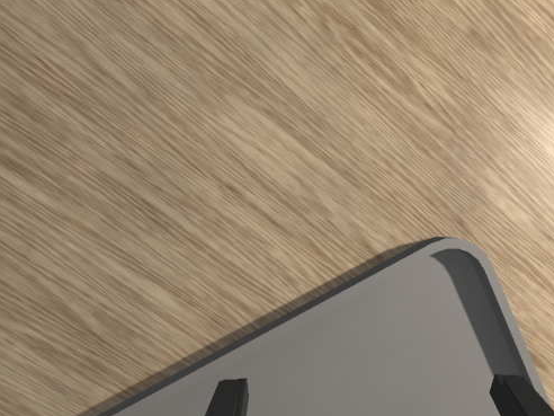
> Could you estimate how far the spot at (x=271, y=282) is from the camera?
0.258 m
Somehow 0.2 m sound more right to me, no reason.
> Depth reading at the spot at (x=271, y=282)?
0.258 m
